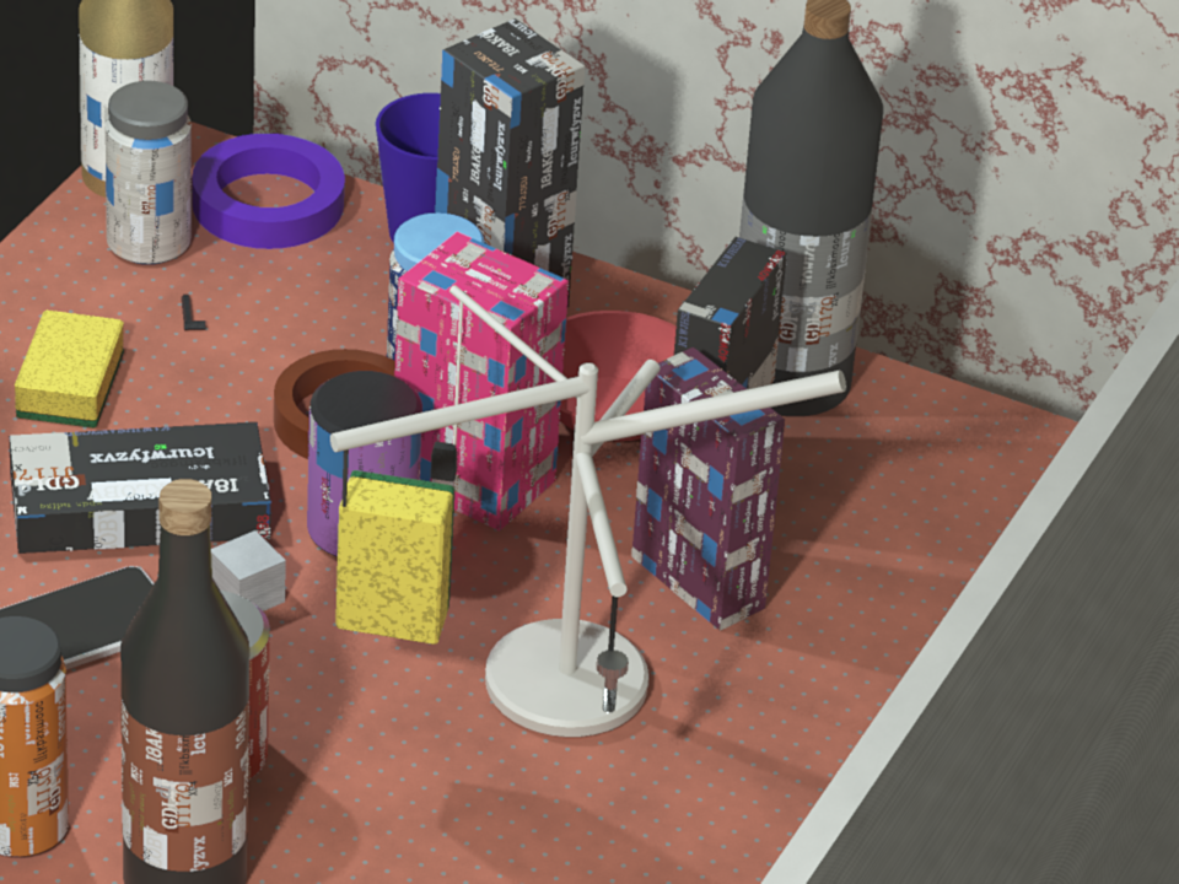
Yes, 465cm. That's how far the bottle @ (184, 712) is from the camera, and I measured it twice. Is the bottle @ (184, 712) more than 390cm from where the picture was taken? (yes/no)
Yes.
